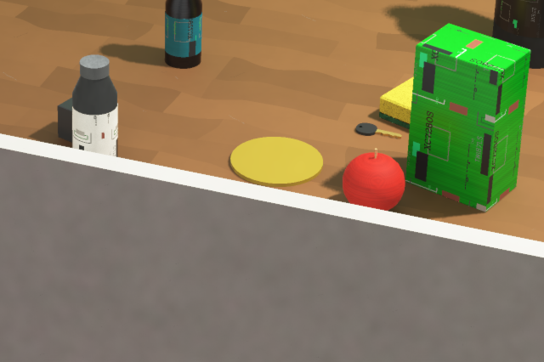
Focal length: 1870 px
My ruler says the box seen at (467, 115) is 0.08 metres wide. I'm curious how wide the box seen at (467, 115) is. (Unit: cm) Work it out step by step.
Actual size ≈ 8.0 cm, as given
There's nothing to calculate: the width is 8.0 cm.
